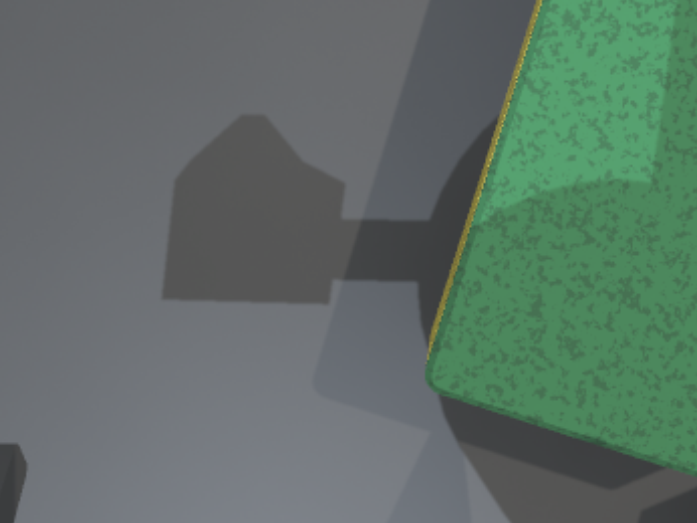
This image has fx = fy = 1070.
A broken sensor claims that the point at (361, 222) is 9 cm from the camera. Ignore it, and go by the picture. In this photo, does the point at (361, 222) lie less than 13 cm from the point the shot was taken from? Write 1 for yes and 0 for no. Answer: 0
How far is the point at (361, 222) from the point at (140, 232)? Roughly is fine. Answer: Approximately 4 cm.
